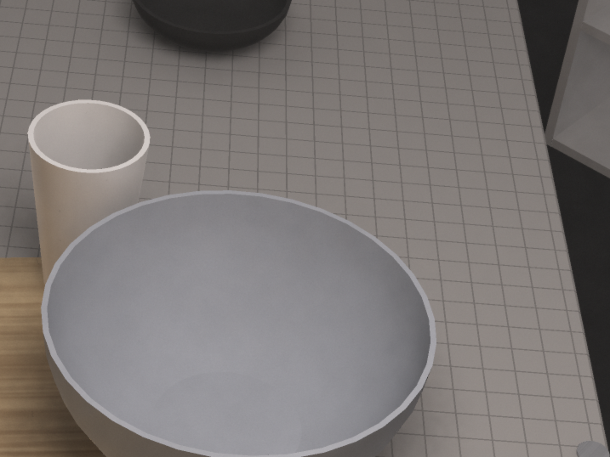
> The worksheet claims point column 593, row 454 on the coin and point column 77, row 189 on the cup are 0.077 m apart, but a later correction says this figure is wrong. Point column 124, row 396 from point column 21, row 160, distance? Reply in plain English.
Measured in 3D, the distance from point column 124, row 396 to point column 21, row 160 is 0.226 m.
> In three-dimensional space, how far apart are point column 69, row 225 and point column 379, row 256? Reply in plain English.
The straight-line distance between point column 69, row 225 and point column 379, row 256 is 0.171 m.
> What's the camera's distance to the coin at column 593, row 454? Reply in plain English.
The camera depth at the coin at column 593, row 454 is 0.933 m.
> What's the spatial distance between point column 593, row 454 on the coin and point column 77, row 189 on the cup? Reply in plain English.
The direct distance between point column 593, row 454 on the coin and point column 77, row 189 on the cup works out to 0.314 m.
